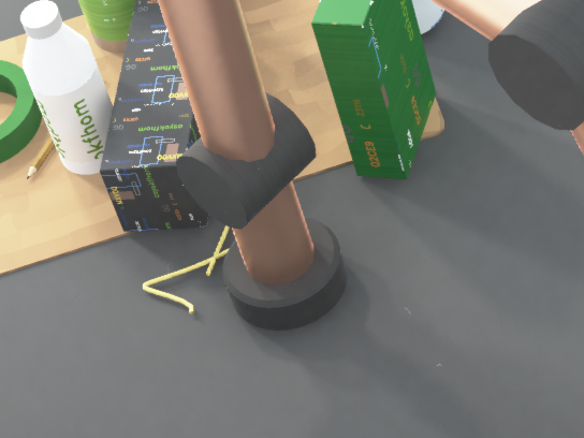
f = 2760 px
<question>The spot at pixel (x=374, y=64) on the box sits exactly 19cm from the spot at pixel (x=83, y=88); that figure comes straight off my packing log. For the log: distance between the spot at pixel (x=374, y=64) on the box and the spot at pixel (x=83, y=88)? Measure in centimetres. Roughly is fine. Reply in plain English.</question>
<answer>19cm, going by the figure you gave.</answer>
